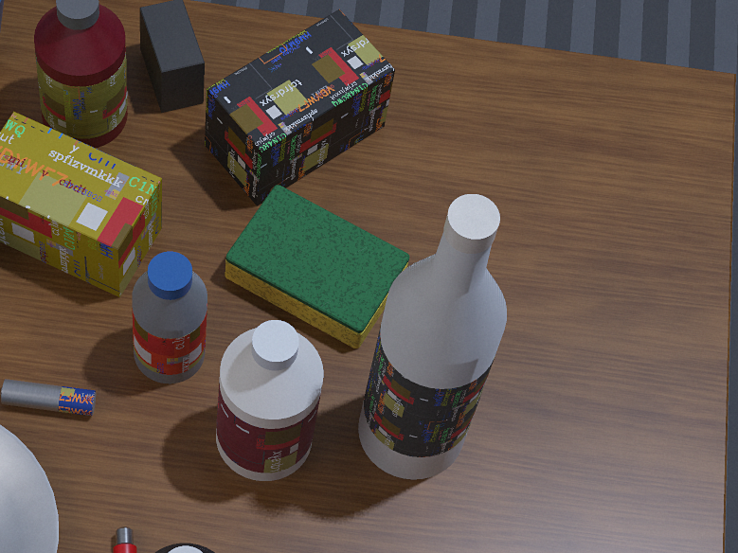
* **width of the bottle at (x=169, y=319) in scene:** 0.05 m
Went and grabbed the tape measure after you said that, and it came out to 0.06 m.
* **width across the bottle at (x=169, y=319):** 0.06 m
